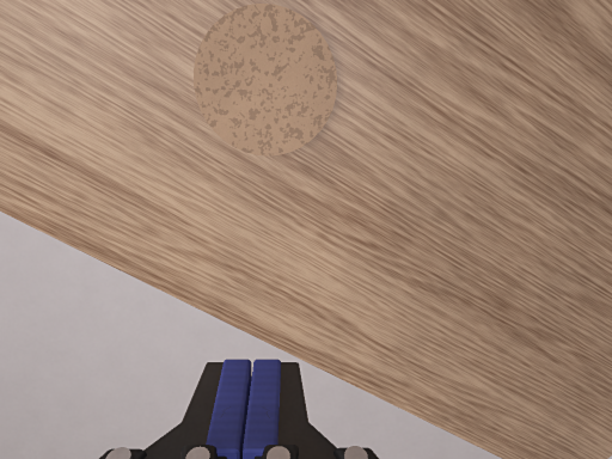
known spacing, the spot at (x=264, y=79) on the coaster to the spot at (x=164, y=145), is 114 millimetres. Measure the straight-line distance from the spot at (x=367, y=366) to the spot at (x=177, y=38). 397 millimetres
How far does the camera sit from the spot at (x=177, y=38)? 354 millimetres
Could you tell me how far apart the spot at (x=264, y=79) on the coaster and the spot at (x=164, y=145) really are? 114 millimetres
